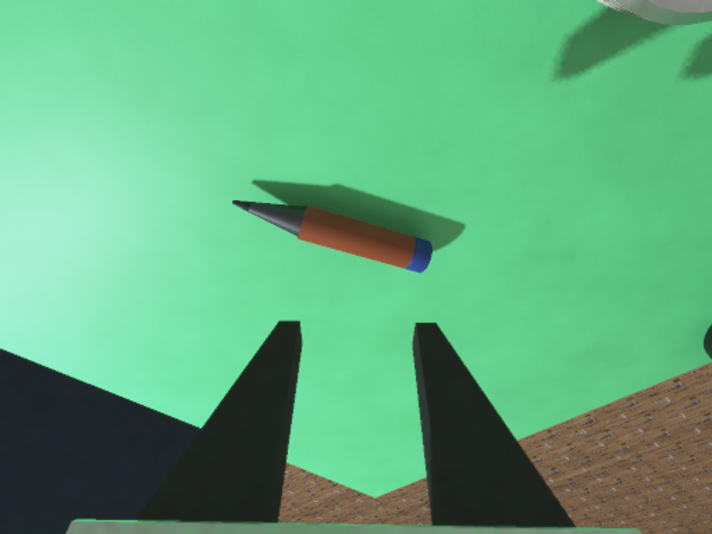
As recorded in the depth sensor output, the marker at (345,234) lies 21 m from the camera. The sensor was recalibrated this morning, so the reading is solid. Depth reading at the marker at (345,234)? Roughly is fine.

That 21 m doesn't fit this picture. I'd estimate 21 centimeters.

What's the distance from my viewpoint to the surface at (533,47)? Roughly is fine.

17 centimeters.

